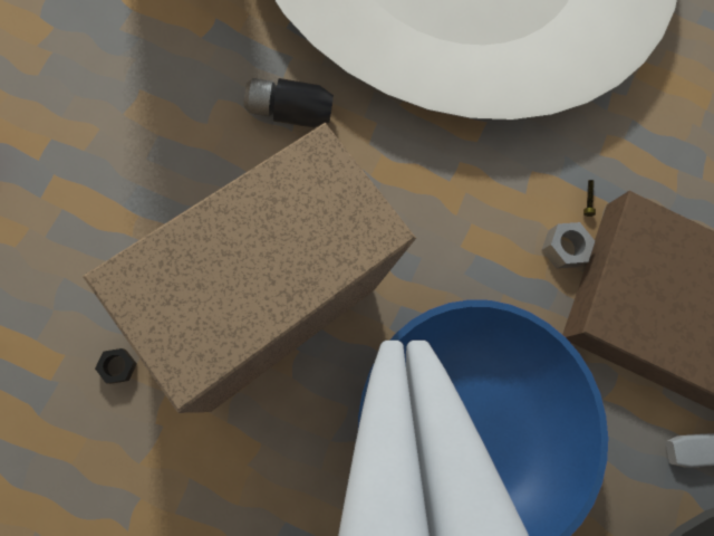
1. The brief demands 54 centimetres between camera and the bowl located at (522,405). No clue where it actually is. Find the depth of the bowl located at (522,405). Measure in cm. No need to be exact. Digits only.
25
